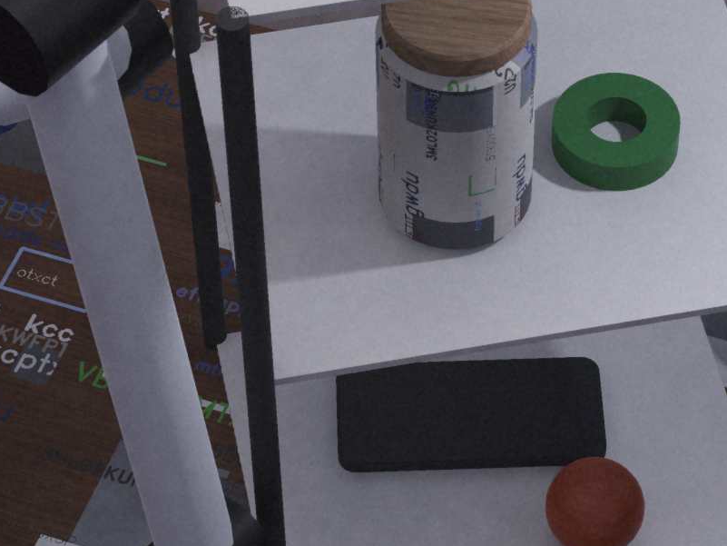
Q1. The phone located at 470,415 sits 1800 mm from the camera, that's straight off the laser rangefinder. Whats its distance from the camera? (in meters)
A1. It's 1.8 m away.

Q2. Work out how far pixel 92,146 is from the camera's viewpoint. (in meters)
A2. The depth is 1.31 m.

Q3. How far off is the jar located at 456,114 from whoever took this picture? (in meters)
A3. Depth: 1.46 m.

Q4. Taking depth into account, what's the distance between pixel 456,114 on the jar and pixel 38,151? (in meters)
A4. 0.56 m

